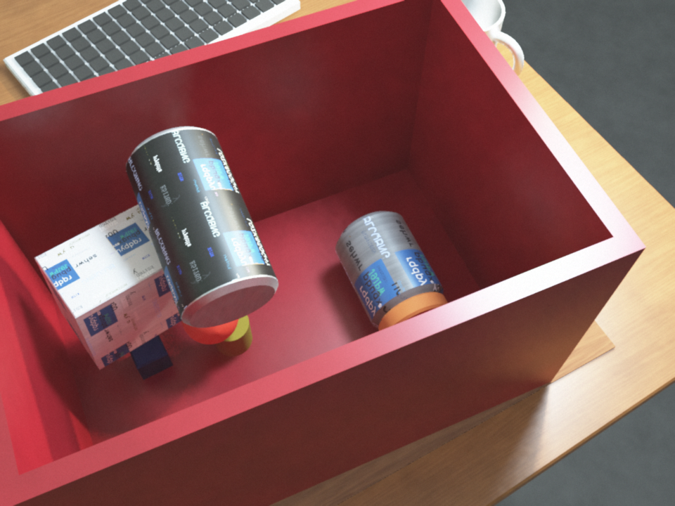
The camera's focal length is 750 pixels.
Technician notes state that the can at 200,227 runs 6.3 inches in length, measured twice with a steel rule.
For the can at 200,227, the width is 3 inches.
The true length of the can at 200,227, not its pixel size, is 6.3 inches.
